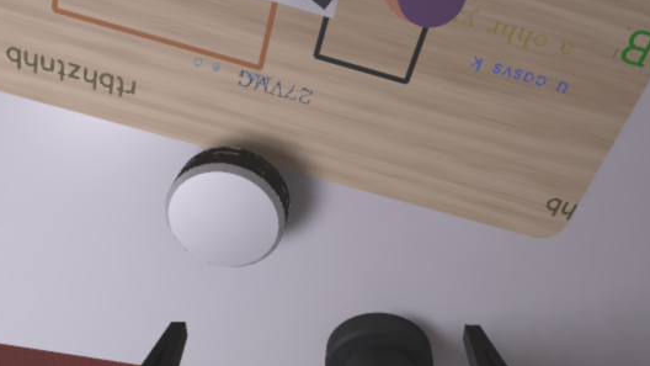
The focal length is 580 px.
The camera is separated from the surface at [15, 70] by 39.4 cm.
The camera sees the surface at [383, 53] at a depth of 37.1 cm.
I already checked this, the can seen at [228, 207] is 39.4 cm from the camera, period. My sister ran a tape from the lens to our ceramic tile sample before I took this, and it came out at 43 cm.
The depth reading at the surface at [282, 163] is 41.4 cm.
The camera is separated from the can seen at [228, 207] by 39.4 cm.
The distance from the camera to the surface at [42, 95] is 40.1 cm.
